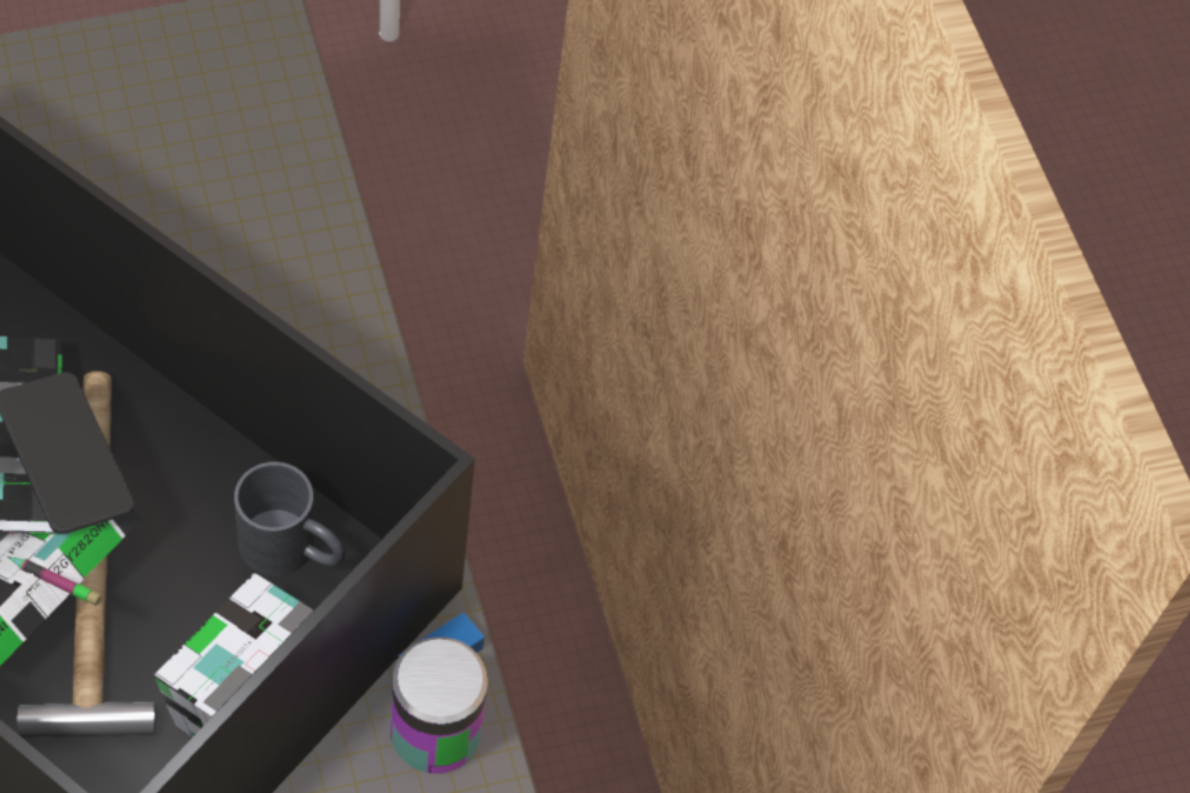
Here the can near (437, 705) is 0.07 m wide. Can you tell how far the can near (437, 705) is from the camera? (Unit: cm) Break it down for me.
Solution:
True span ~ 7.0 cm (from the question)
Edge pixels: (392, 703), (483, 707)
Span in pixels = sqrt((483 - 392)**2 + (707 - 703)**2) = 91 px
Focal length ~ 2330 px
Distance = focal length * true span / span in pixels = 2330 * 7.0 / 91 = 179.2 cm
